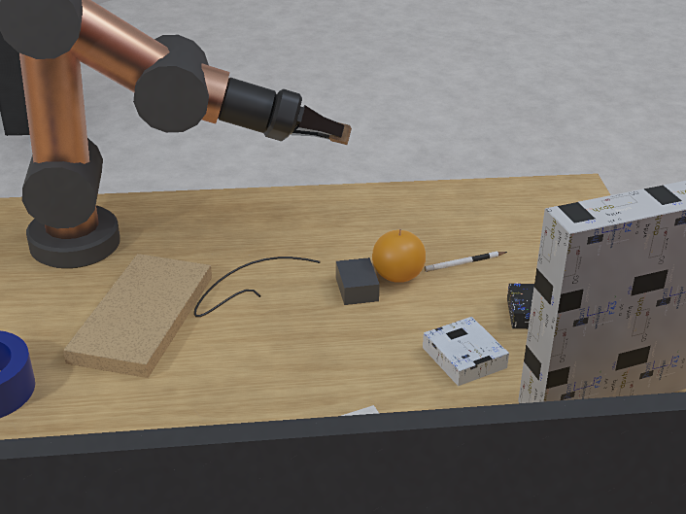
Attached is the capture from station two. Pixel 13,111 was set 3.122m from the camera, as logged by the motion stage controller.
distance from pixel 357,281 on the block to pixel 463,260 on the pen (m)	0.177
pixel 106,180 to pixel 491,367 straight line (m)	1.918
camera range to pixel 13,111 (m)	3.122
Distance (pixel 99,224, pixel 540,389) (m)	0.696
